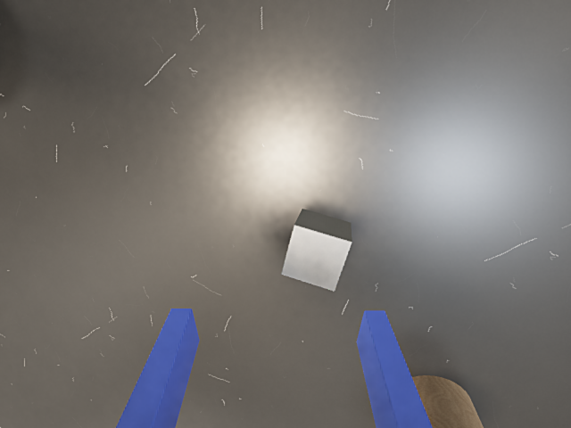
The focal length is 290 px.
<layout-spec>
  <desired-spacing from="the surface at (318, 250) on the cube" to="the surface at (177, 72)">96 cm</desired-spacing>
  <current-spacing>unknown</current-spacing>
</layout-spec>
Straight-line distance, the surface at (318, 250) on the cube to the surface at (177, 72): 13 cm.
